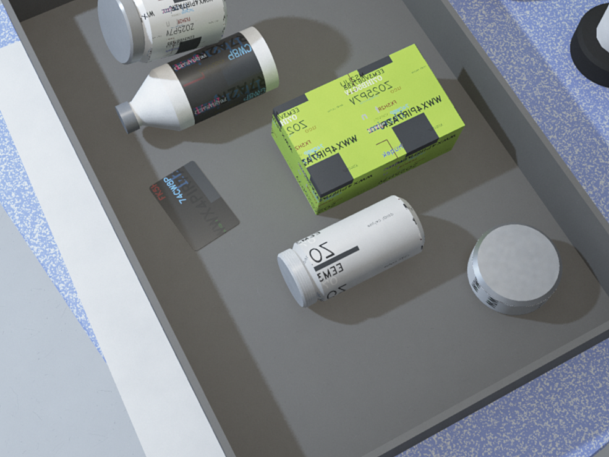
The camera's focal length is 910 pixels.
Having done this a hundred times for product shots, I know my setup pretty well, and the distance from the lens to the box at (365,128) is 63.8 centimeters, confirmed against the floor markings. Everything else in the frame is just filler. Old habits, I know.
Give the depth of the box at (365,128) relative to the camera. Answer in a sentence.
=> That's given as 63.8 centimeters.
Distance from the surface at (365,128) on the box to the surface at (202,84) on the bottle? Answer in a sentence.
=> It comes to 12.1 centimeters.
